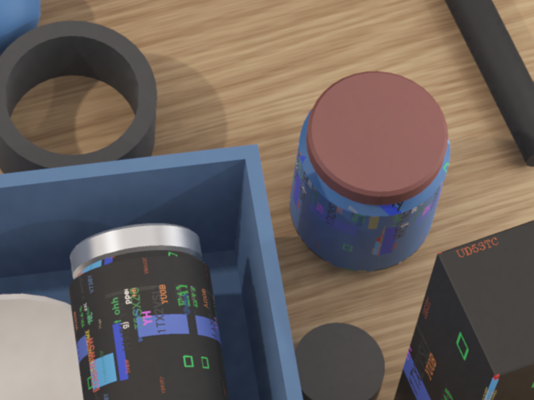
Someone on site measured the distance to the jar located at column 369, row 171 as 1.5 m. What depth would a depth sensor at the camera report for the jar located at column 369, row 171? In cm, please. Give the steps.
Depth ≈ 150.0 cm, as given
So the depth is 150.0 cm.
